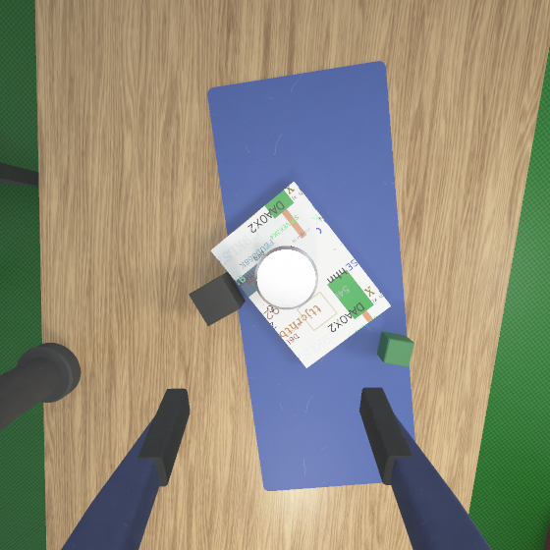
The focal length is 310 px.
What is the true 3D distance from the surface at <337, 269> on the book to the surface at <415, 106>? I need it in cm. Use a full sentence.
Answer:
The surface at <337, 269> on the book and the surface at <415, 106> are 24.3 centimetres apart.
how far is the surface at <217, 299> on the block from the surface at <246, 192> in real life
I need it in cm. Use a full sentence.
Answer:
The vector from the surface at <217, 299> on the block to the surface at <246, 192> has a length of 15.7 centimetres.
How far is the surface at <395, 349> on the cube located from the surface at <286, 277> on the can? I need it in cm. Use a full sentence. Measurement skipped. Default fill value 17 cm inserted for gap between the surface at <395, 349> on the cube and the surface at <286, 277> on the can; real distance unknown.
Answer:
A string stretched from the surface at <395, 349> on the cube to the surface at <286, 277> on the can would measure 18 centimetres.
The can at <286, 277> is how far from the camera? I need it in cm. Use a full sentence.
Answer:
The camera is separated from the can at <286, 277> by 40.9 centimetres.
